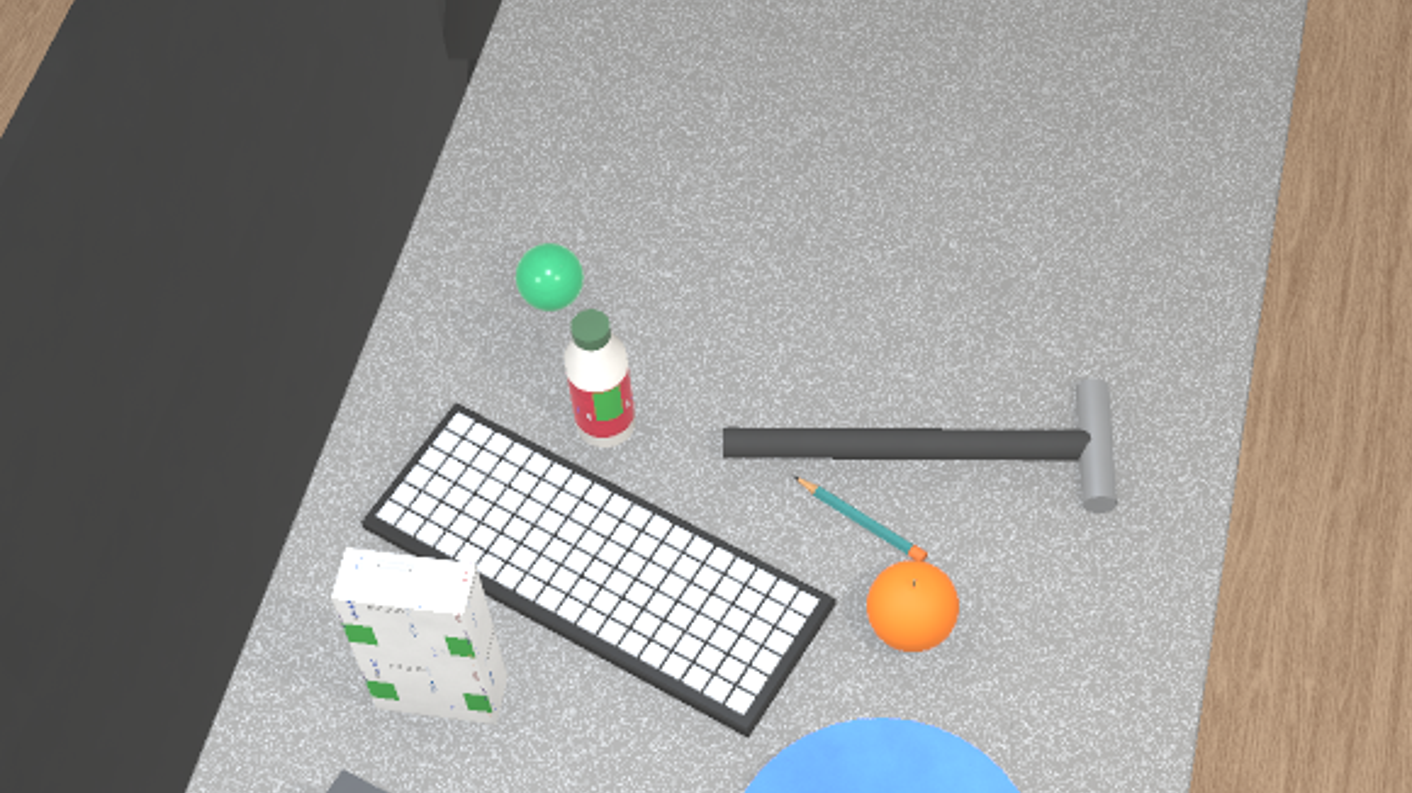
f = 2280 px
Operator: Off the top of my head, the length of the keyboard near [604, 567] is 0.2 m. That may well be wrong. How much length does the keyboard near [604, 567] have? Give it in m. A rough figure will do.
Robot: I'd put the keyboard near [604, 567] at 0.4 m.
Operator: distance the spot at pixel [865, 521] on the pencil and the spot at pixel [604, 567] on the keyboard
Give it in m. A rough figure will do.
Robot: Straight line: 0.2 m.
